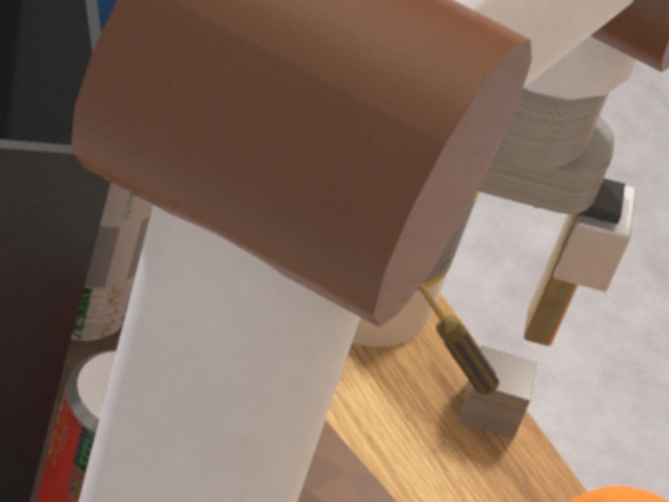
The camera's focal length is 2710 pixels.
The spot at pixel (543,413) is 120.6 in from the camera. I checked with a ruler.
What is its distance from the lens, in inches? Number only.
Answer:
120.6
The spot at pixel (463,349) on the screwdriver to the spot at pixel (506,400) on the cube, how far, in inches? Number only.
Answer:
6.2
